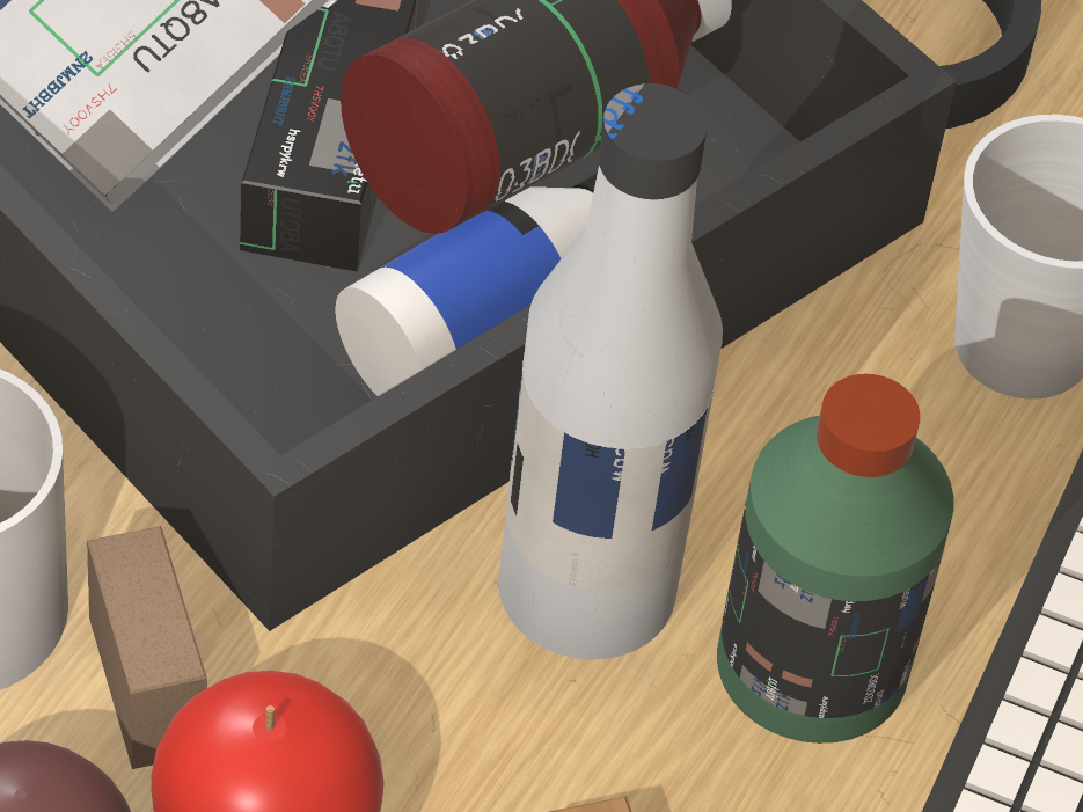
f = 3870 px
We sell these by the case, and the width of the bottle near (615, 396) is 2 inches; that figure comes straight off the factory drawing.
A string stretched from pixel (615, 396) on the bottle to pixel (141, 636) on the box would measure 6 inches.
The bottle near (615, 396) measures 2 inches across.
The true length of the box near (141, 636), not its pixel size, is 2 inches.
